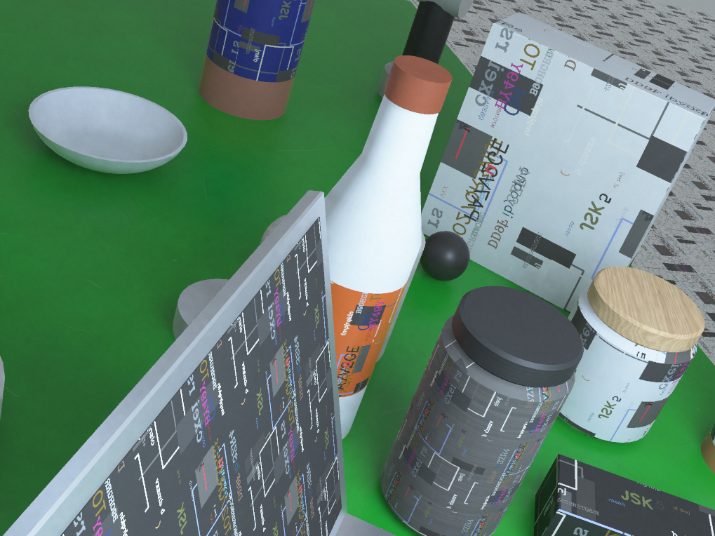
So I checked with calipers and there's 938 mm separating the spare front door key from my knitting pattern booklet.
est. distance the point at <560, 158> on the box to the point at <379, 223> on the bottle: 291 mm
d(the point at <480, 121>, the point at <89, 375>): 366 mm
